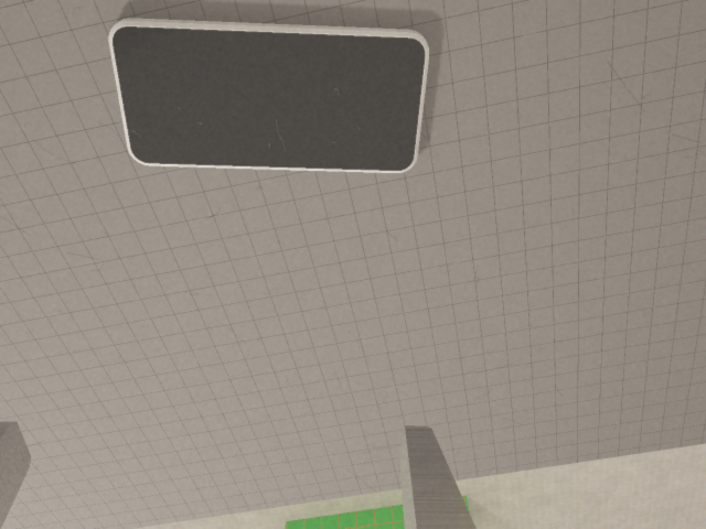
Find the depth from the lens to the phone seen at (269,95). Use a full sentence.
Seen from the camera, the phone seen at (269,95) lies at a depth of 28.5cm.
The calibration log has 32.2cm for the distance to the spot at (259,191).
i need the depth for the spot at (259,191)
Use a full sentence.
The camera sees the spot at (259,191) at a depth of 32.2cm.
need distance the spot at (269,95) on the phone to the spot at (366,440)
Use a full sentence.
Taking depth into account, the spot at (269,95) on the phone and the spot at (366,440) are 26cm apart.
